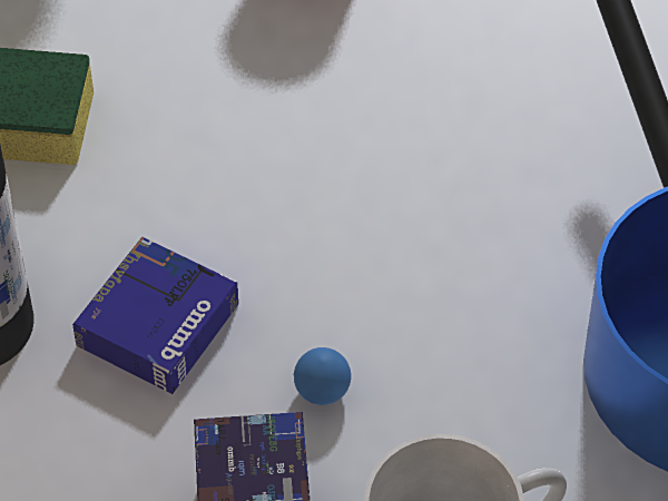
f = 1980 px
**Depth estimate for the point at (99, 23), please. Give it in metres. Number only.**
1.463

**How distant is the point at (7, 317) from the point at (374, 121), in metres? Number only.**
0.312

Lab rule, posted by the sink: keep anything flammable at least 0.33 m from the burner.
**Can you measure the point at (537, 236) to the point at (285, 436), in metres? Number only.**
0.276

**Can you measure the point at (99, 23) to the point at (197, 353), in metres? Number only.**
0.307

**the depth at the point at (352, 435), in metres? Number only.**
1.256

